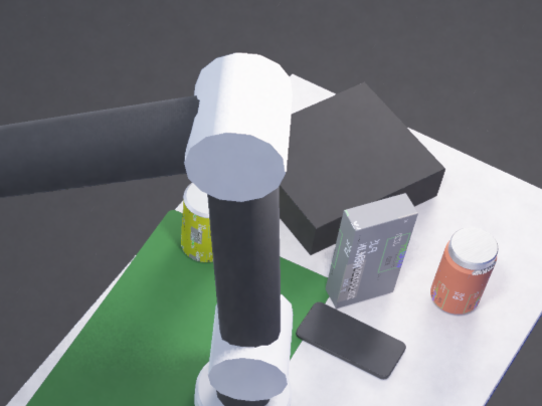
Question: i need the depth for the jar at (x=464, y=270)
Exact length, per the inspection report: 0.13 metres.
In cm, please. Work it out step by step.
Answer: Actual size ~ 13.0 cm (given)
Opposite edges: (447, 312), (481, 229)
Size in the image = sqrt((481 - 447)**2 + (312 - 229)**2) = 90 px
Focal length ~ 1200 px
Distance = focal length * actual size / size in the image = 1200 * 13.0 / 90 = 173.3 cm
